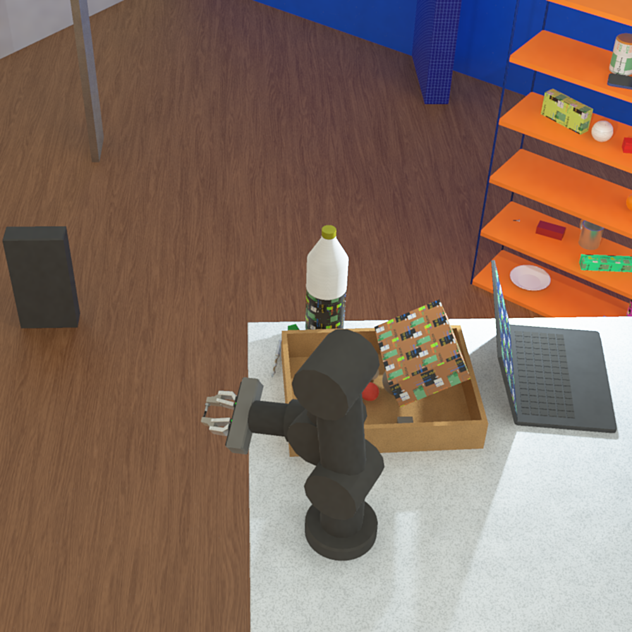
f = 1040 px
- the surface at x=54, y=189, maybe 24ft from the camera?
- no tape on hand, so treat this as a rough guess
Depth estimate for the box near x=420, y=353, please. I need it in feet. about 7ft
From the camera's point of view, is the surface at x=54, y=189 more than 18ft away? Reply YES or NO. NO
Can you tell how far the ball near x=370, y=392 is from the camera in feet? about 7ft
